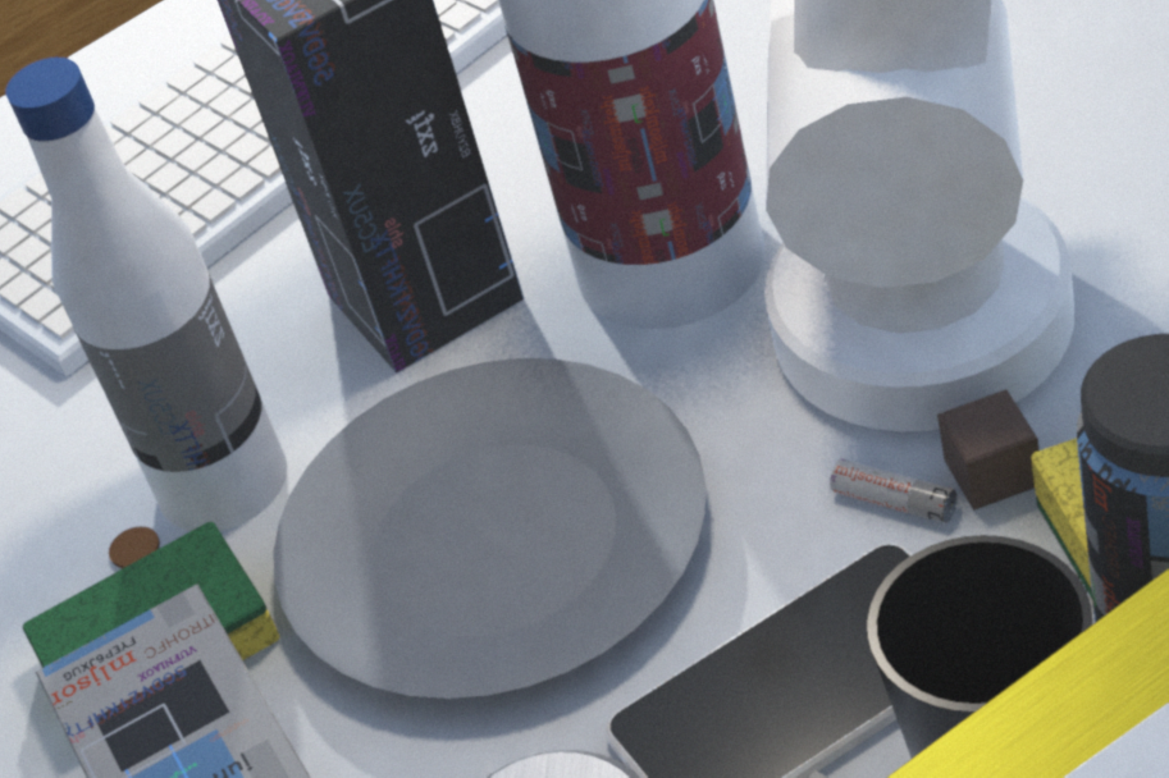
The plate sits 103 cm from the camera.
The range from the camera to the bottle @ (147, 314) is 98.3 cm.
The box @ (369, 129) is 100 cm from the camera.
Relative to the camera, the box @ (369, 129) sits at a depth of 100 cm.
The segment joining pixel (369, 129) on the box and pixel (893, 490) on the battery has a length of 25.6 cm.
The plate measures 17.7 cm across.
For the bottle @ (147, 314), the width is 5.6 cm.
